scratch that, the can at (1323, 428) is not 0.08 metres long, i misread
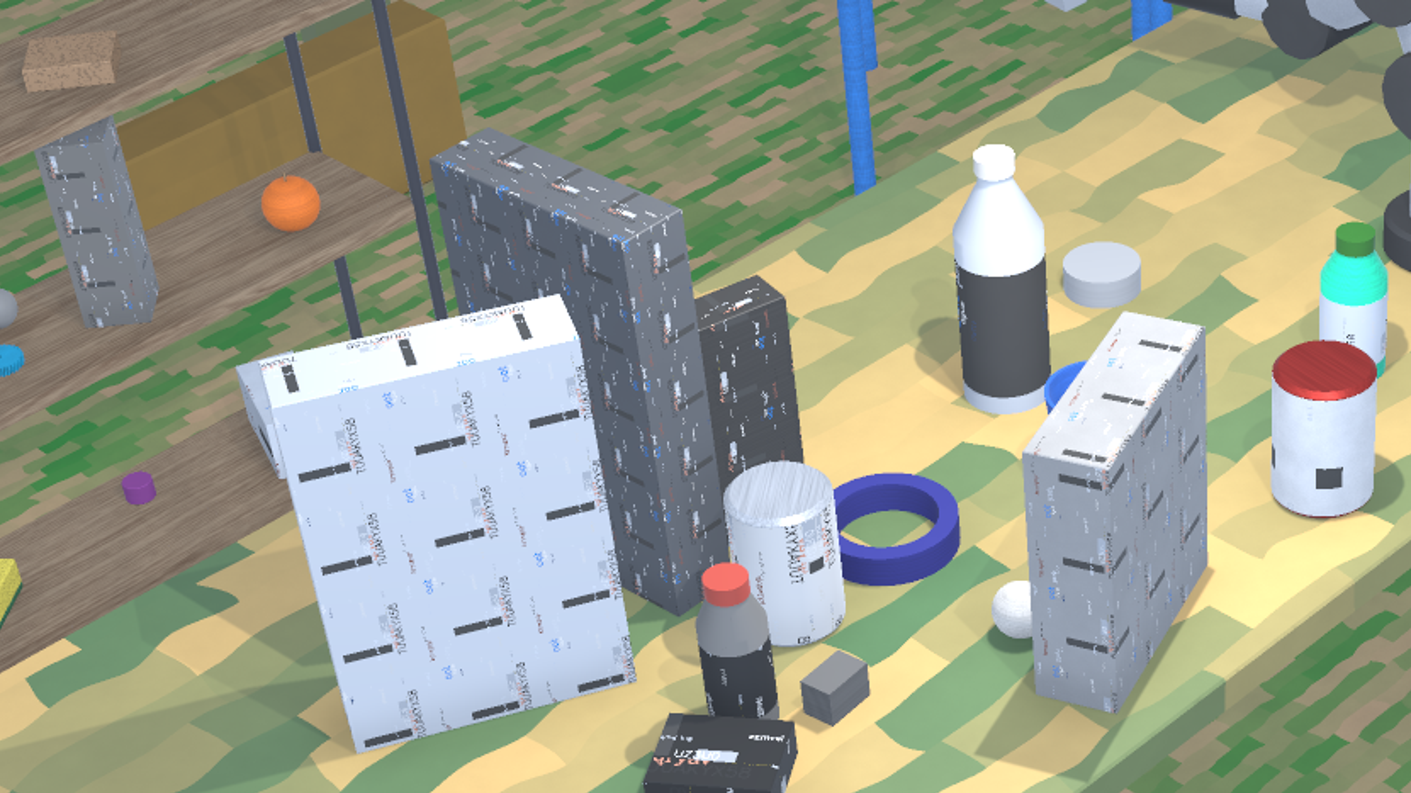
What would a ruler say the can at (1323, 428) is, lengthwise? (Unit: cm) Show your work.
Distance ≈ 208.7 cm
Edge pixels: (1324, 340), (1324, 517)
Apparent size = 517 - 340 = 177 px
Focal length ≈ 2930 px
Actual size = distance * apparent size / focal length = 208.7 * 177 / 2930 = 12.6 cm
